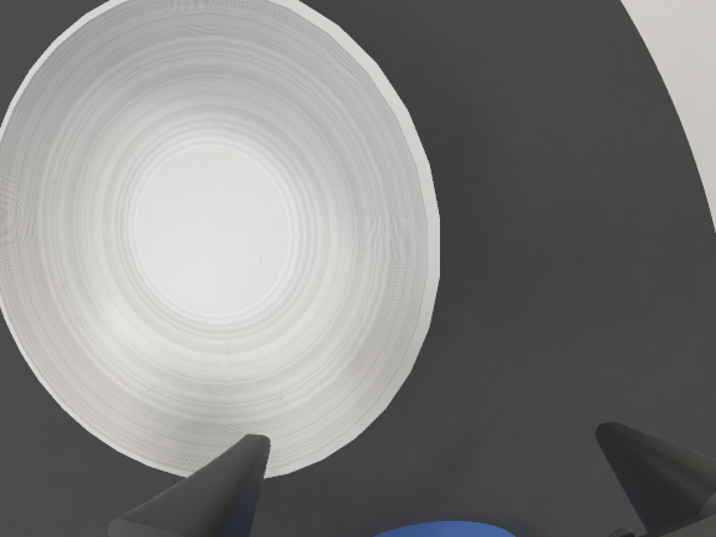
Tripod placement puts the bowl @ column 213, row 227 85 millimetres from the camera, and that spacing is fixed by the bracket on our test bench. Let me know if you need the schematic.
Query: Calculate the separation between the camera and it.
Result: 85 millimetres.
